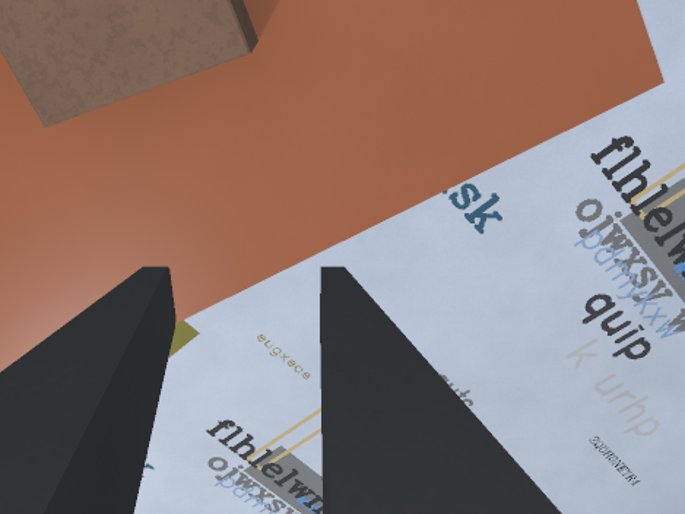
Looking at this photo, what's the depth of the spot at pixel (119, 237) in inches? 10.8 inches
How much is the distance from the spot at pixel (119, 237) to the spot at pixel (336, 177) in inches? 3.9 inches
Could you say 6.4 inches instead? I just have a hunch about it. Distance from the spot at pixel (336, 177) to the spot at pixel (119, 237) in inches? 3.9 inches
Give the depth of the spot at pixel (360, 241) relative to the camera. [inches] 10.9 inches
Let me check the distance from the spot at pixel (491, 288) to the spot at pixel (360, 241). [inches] 2.5 inches
